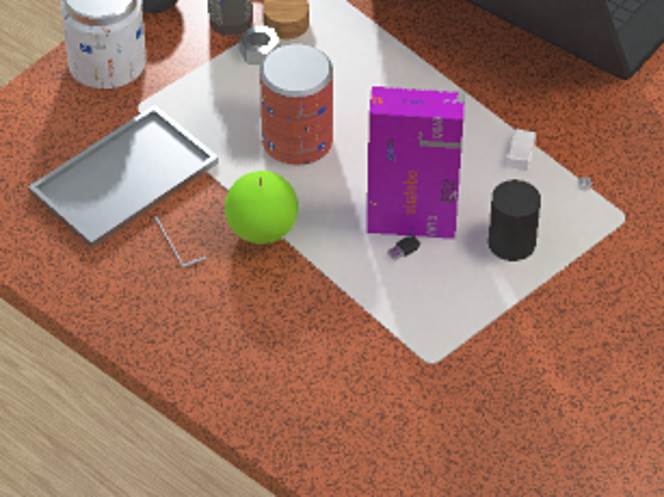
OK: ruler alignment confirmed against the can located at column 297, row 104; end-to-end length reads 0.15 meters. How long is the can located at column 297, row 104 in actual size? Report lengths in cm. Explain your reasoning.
Real size = 15.0 cm, as given
Answer: 15.0 cm
